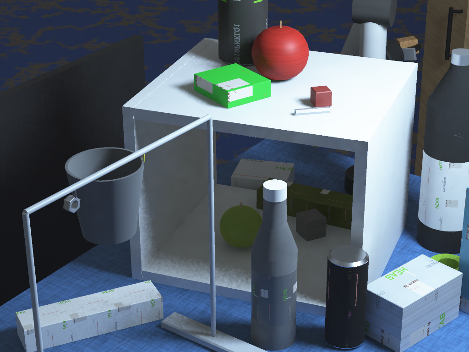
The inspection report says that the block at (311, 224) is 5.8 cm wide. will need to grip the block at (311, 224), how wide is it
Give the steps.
Actual size: about 5.8 cm (your figure)
So the width is 5.8 cm.
